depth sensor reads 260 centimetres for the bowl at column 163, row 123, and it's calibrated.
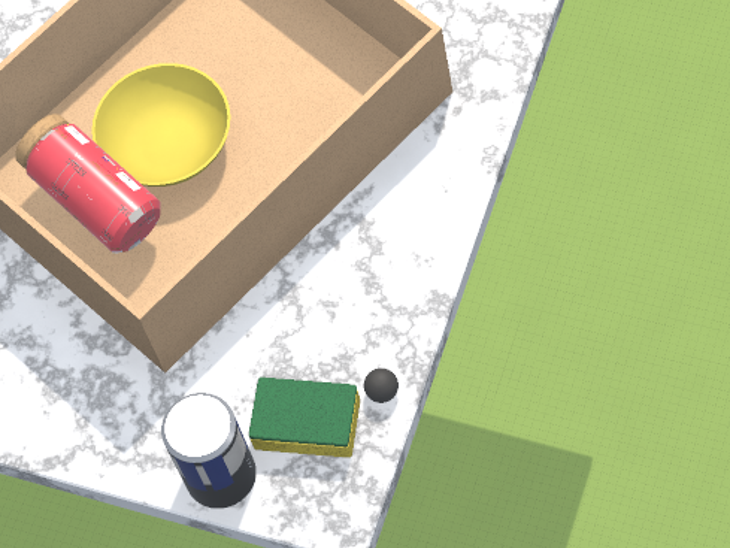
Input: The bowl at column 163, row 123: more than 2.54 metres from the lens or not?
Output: Yes
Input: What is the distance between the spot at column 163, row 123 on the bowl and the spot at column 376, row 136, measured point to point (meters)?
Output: 0.25 metres
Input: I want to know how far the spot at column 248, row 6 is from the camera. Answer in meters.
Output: 2.66 metres
